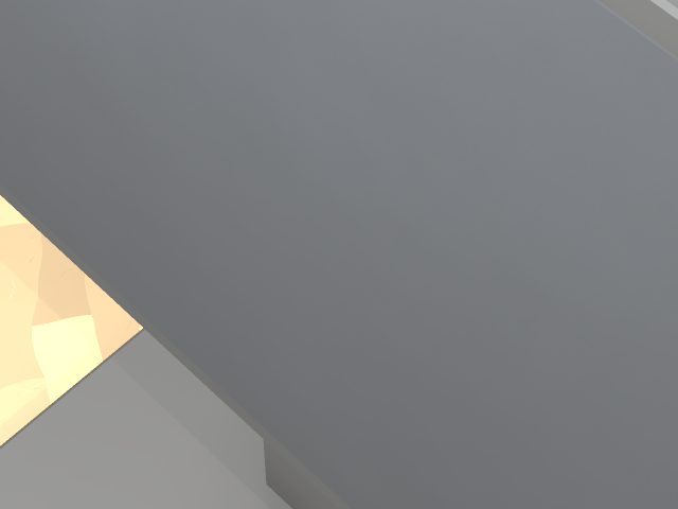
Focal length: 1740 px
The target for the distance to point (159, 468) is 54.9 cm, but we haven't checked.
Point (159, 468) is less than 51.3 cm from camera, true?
No.
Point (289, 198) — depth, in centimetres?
About 43.3 cm.
